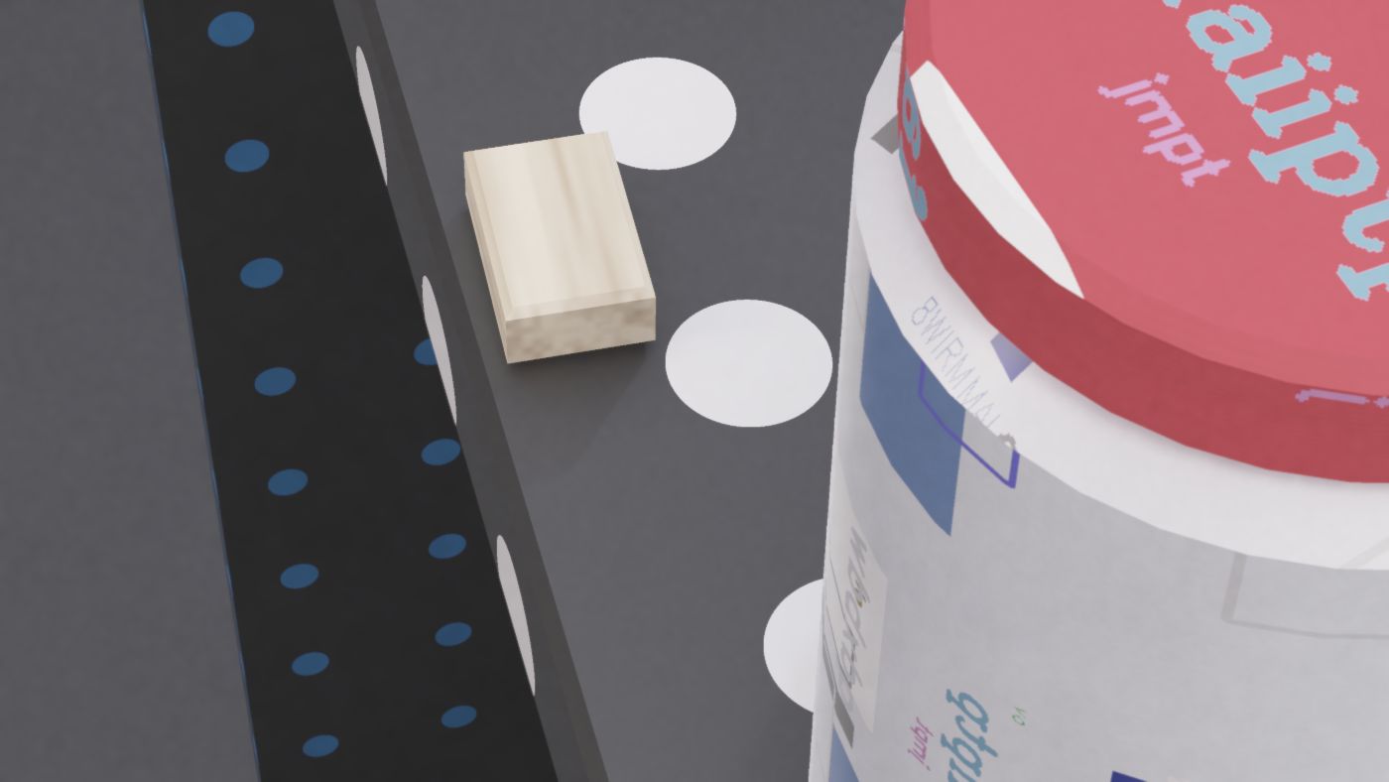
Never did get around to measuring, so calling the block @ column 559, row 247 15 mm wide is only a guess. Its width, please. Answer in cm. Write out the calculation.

Distance ≈ 44.5 cm
Edge pixels: (483, 265), (635, 227)
Apparent span = sqrt((635 - 483)^2 + (265 - 227)^2) = 157 px
Focal length ≈ 3380 px
Actual span = distance * apparent span / focal length = 44.5 * 157 / 3380 = 2.1 cm
